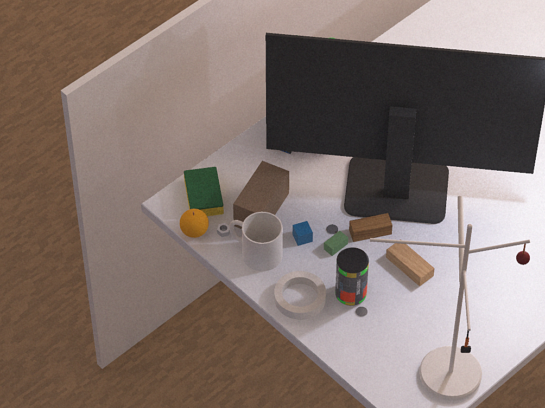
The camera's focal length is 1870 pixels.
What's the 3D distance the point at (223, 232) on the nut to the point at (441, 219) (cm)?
47 centimetres
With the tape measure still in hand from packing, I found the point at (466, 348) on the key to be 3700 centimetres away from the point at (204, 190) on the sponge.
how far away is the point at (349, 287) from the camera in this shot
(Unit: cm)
384 centimetres
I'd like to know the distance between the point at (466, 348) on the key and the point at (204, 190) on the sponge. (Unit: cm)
That 3700 centimetres doesn't fit this picture. I'd estimate 83 centimetres.
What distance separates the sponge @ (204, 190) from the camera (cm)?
405 centimetres
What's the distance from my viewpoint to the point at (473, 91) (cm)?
380 centimetres
